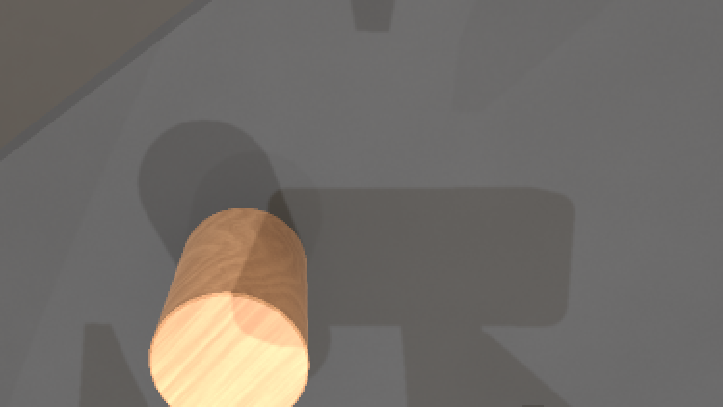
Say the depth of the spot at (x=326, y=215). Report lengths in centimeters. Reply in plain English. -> Close to 15.4 centimeters.
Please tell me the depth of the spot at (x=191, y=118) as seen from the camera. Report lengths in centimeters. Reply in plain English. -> Approximately 14.5 centimeters.
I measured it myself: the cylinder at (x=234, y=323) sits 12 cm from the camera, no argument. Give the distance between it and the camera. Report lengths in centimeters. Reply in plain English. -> You said it's 12 centimeters.
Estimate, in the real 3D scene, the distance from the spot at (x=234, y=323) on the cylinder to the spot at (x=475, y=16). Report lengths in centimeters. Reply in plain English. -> Straight line: 7.2 centimeters.
